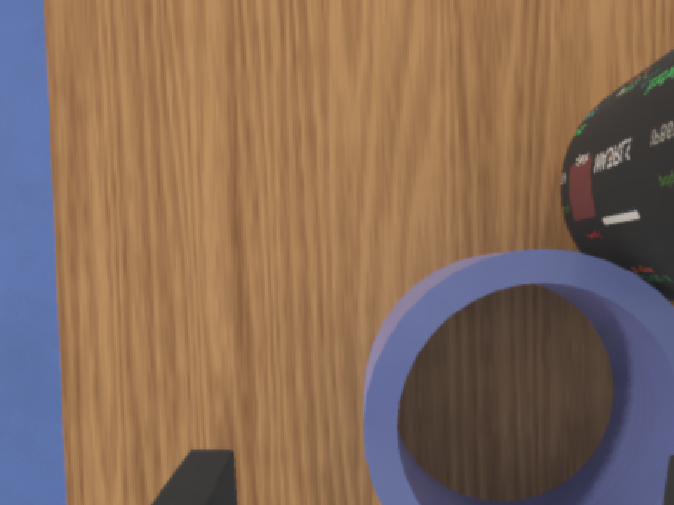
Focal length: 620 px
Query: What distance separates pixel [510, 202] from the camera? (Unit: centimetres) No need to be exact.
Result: approximately 21 centimeters
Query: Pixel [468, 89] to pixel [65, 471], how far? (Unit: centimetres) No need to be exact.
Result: approximately 19 centimeters
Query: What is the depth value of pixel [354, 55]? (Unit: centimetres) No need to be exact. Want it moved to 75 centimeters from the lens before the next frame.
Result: approximately 21 centimeters
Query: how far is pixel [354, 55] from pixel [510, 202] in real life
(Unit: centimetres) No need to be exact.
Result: approximately 7 centimeters
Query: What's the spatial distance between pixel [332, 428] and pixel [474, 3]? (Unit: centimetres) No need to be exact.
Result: approximately 15 centimeters
